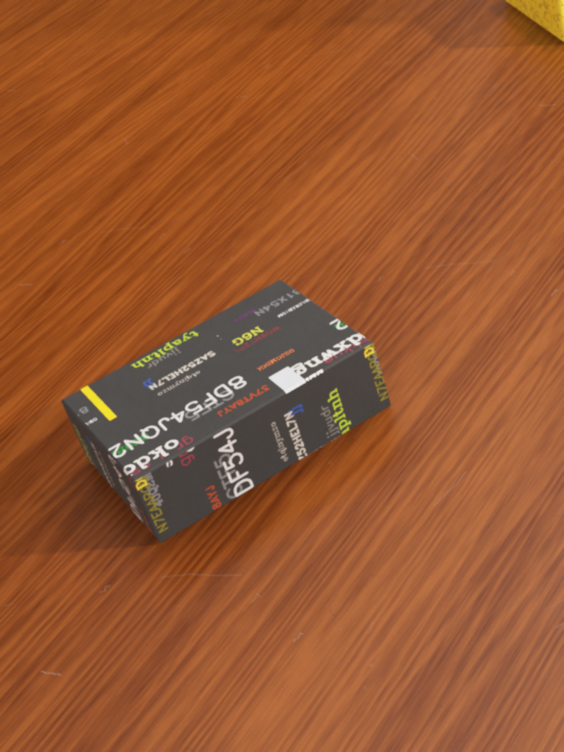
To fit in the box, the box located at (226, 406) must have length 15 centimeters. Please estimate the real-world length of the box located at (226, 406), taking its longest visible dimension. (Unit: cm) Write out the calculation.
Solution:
Distance ~ 52.8 cm
Endpoints: (103, 476), (351, 328)
Size in pixels = sqrt((351 - 103)**2 + (476 - 328)**2) = 289 px
Focal length ~ 1380 px
Real size = distance * size in pixels / focal length = 52.8 * 289 / 1380 = 11.1 cm
